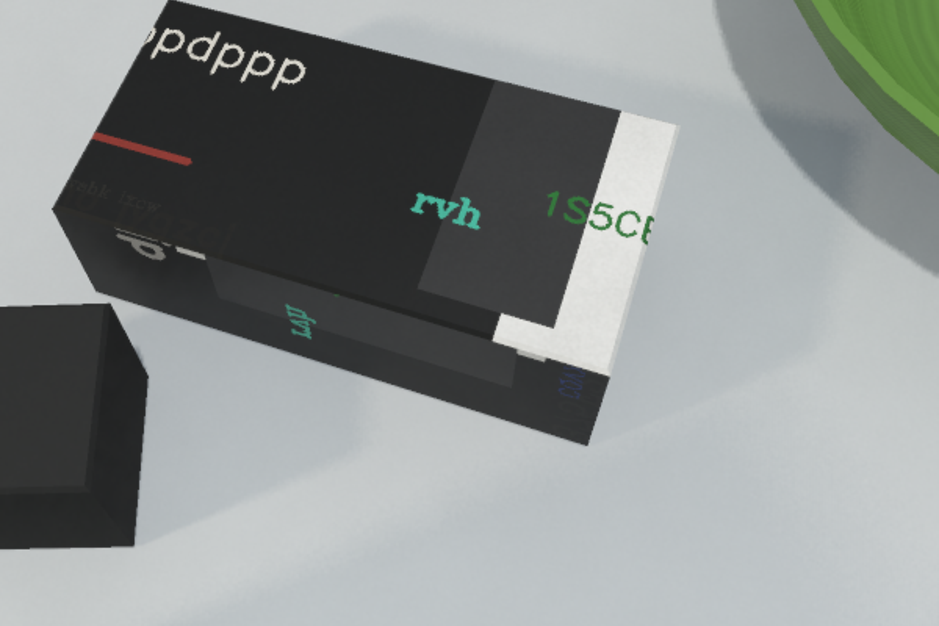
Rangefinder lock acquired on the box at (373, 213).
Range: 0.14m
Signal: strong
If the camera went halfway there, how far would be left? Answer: That comes to 0.07m.
